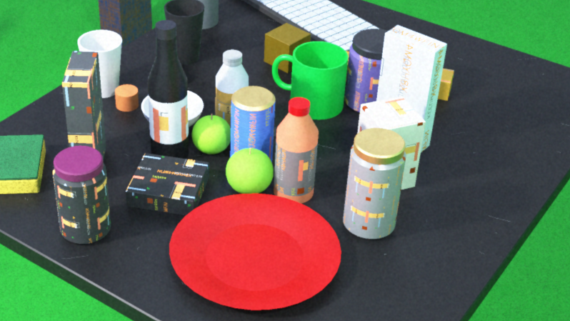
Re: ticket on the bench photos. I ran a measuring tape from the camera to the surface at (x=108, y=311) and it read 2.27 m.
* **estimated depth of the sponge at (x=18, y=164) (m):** 1.39
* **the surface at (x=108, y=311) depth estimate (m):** 2.27
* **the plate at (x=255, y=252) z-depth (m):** 1.31
